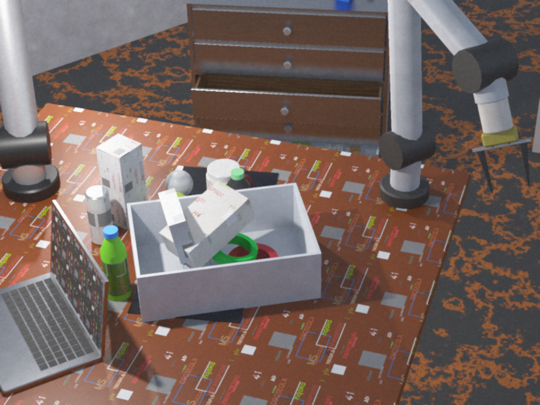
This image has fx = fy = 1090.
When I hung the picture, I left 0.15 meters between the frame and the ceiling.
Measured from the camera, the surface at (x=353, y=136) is 4.15 meters away.
